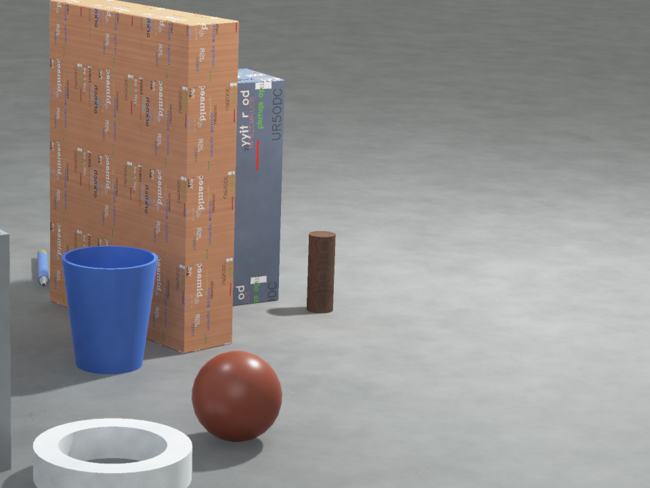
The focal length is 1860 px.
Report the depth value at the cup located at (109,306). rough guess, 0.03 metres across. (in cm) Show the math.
Real size ≈ 6.6 cm
Edges: (68, 309), (149, 309)
Size in the image = 149 − 68 = 81 px
Depth = focal length × real size / size in the image = 1860 × 6.6 / 81 = 151.6 cm
